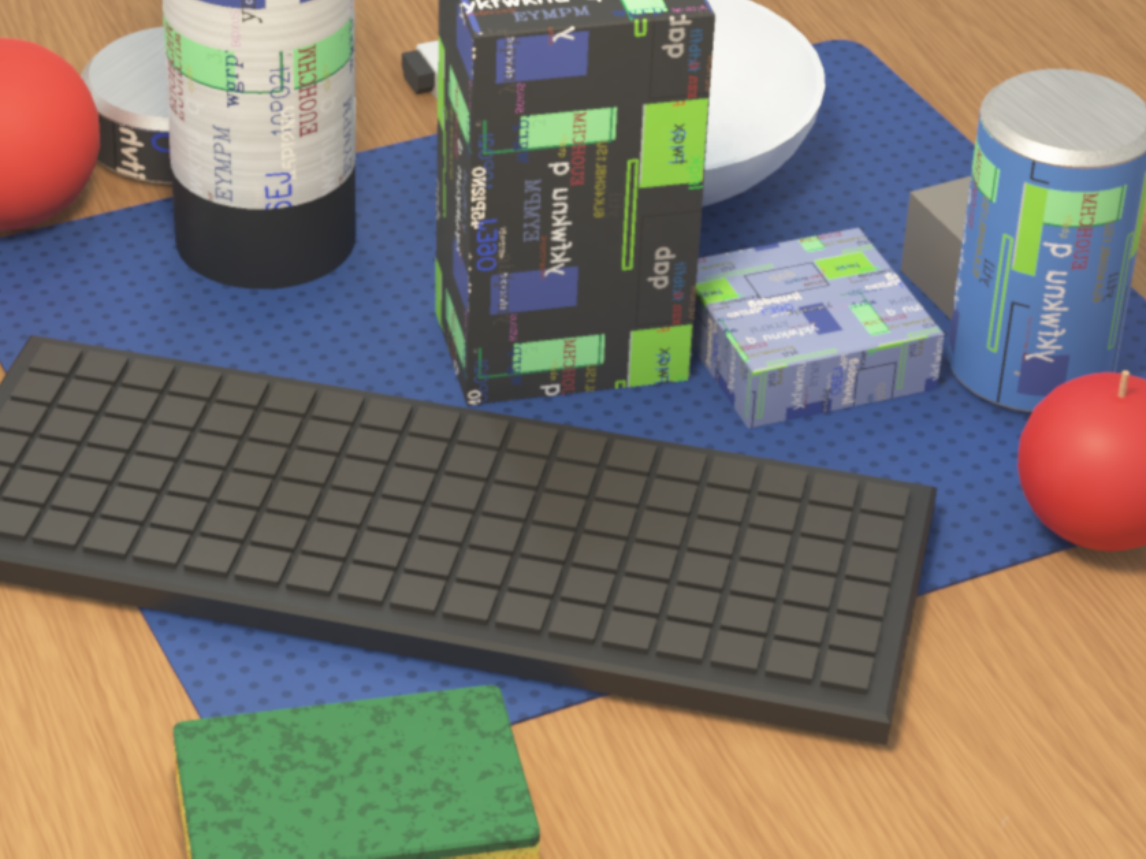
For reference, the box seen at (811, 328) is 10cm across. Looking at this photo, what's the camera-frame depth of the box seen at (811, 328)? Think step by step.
True size ≈ 10.0 cm (as stated)
Edges: (696, 349), (918, 302)
Apparent size = sqrt((918 - 696)^2 + (349 - 302)^2) = 227 px
Focal length ≈ 3000 px
Depth = focal length * true size / apparent size = 3000 * 10.0 / 227 = 132.2 cm
